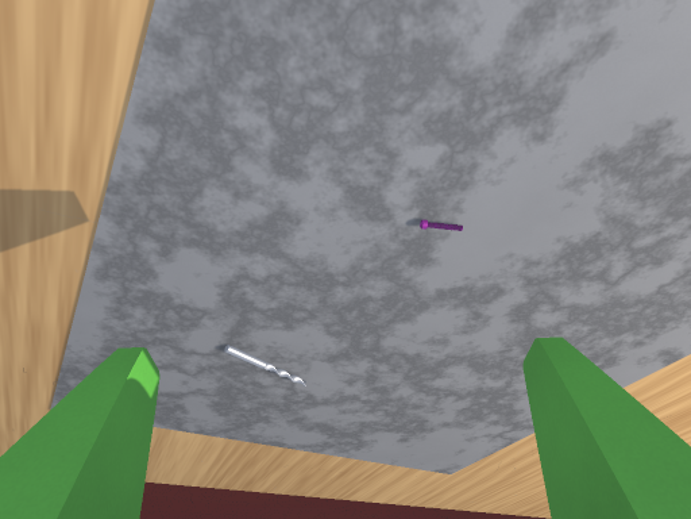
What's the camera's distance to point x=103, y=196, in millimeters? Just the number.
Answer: 210
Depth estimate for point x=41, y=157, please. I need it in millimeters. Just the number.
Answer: 194
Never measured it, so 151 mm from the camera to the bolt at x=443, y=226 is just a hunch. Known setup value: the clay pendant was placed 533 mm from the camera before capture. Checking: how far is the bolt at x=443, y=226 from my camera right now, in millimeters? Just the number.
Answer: 226
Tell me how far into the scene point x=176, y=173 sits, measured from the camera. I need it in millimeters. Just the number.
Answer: 201
